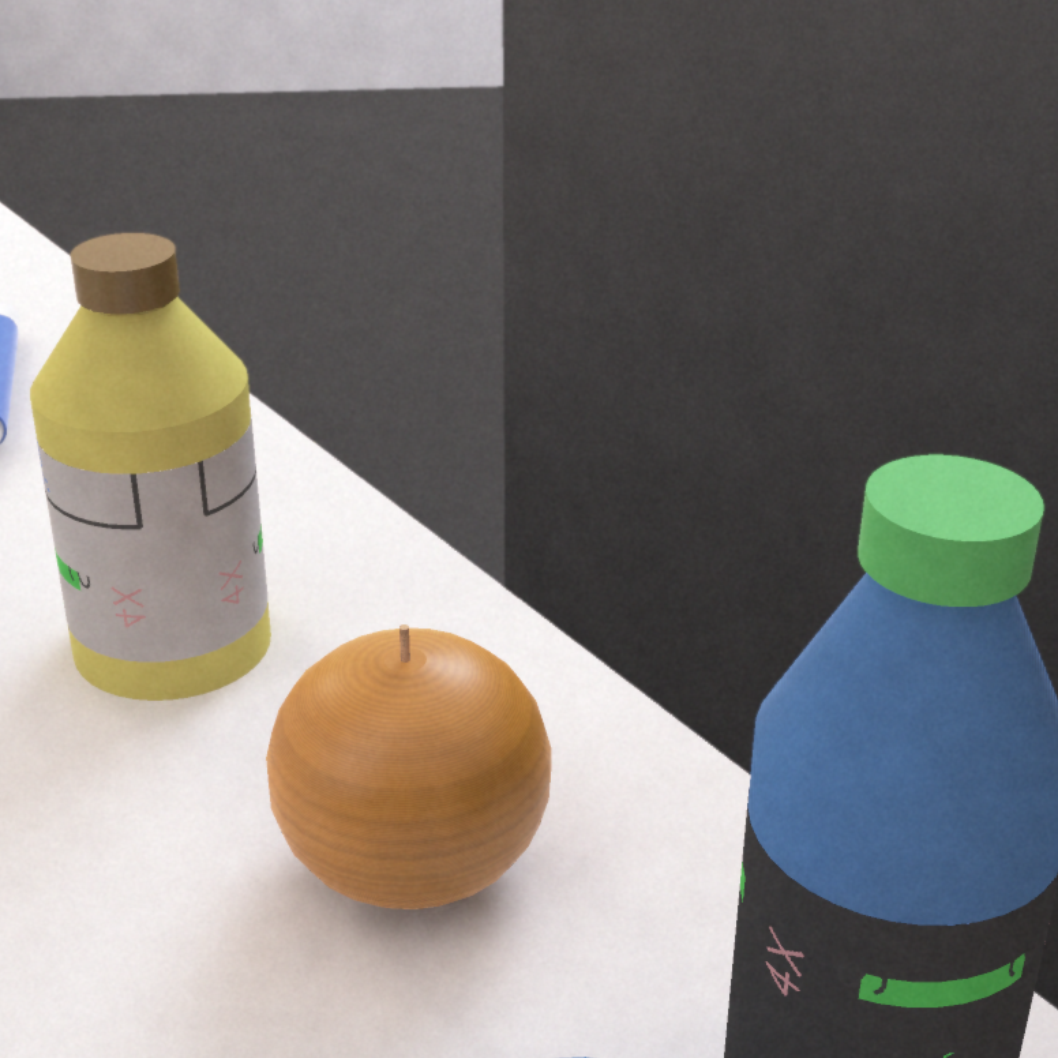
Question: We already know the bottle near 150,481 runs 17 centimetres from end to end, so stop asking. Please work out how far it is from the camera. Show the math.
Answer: Actual size ~ 17.0 cm (your figure)
Edge pixels: (117, 235), (183, 696)
Size in pixels = sqrt((183 - 117)**2 + (696 - 235)**2) = 466 px
Focal length ~ 1700 px
Depth = focal length * actual size / size in pixels = 1700 * 17.0 / 466 = 62.0 cm
